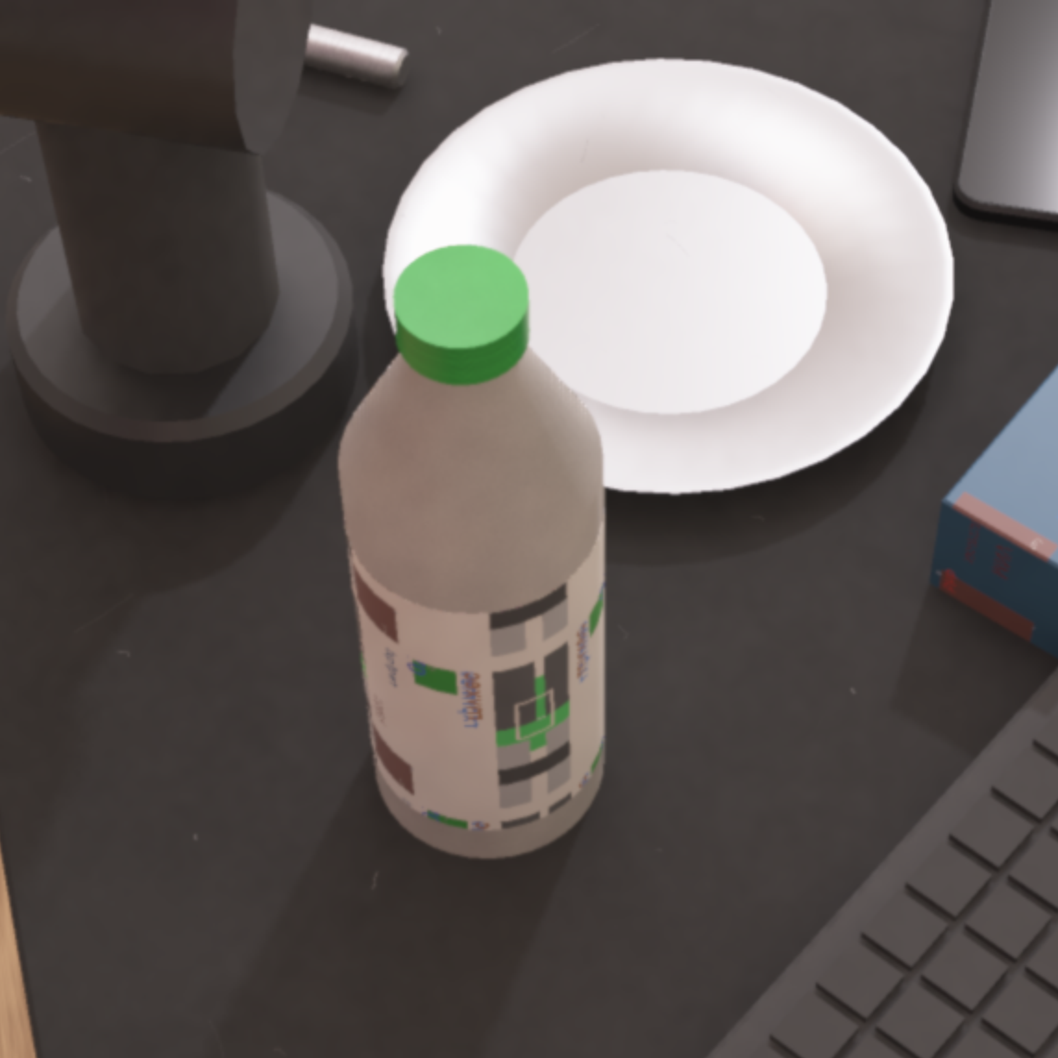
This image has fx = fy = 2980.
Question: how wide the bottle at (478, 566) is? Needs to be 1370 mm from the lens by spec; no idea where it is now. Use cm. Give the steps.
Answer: Distance from the camera ≈ 70.7 cm
Edge pixels: (351, 555), (604, 546)
Span in pixels = sqrt((604 - 351)^2 + (555 - 546)^2) = 253 px
True span = distance from the camera * span in pixels / focal length = 70.7 * 253 / 2980 = 6.0 cm
